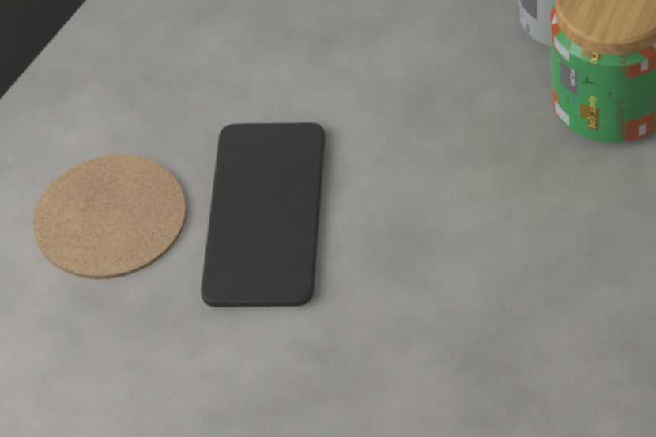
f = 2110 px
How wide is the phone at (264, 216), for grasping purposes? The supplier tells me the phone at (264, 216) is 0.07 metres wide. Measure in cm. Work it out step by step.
True span = 7.0 cm, as given
So the width is 7.0 cm.
